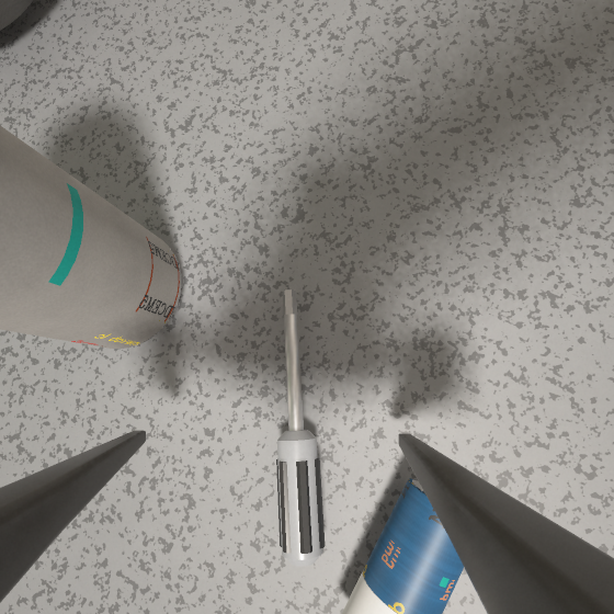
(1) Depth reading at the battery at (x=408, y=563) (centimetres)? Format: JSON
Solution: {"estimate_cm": 12.8}
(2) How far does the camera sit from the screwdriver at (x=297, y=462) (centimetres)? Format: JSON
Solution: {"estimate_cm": 14.9}
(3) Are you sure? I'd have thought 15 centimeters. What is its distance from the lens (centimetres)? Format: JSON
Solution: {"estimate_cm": 14.9}
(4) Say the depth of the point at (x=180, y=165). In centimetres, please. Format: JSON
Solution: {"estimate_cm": 19.9}
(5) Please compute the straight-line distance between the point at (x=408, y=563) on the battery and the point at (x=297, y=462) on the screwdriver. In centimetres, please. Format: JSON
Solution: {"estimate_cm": 4.6}
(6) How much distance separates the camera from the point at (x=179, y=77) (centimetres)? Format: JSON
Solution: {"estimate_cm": 21}
